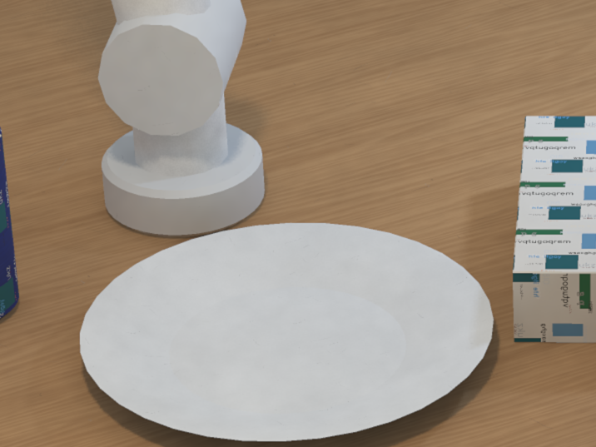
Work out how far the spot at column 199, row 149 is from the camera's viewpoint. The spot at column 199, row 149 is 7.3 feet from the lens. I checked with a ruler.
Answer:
7.3 feet, as you mentioned.
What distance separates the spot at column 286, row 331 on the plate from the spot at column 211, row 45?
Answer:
It comes to 0.6 feet.
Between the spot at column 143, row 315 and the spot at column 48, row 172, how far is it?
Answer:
0.7 feet
